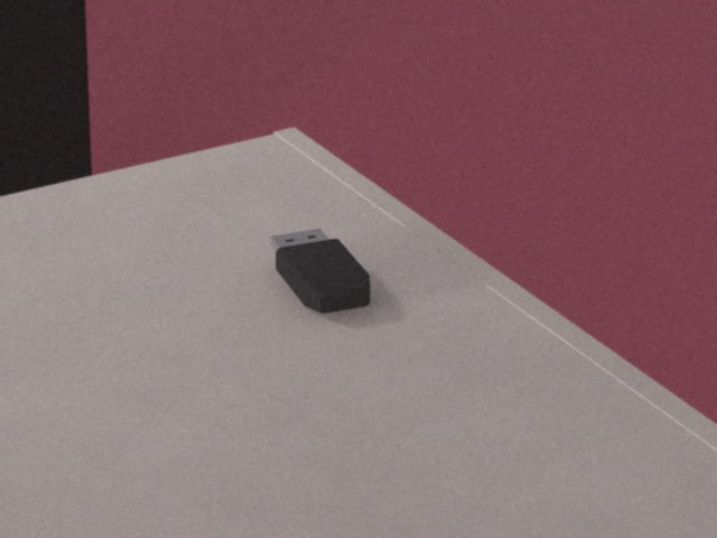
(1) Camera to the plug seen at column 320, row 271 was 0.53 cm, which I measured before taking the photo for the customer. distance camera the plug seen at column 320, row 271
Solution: 0.53 cm can't be right. It looks like about 0.528 m.
